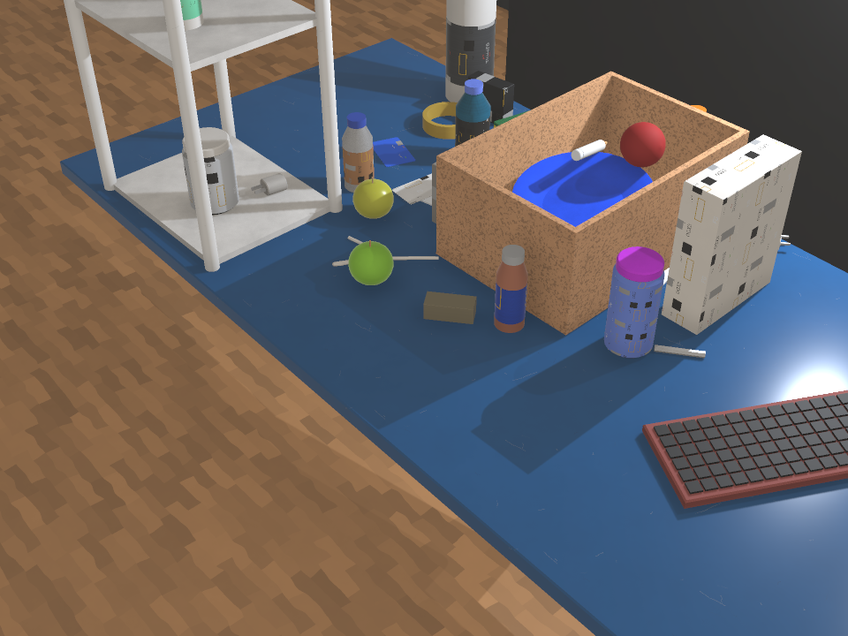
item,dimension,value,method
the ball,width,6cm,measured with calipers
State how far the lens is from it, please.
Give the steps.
True size ~ 6.0 cm (given)
Edges: (622, 155), (662, 134)
Apparent size = sqrt((662 - 622)**2 + (155 - 134)**2) = 45 px
Focal length ~ 1110 px
Depth = focal length * true size / apparent size = 1110 * 6.0 / 45 = 148.0 cm
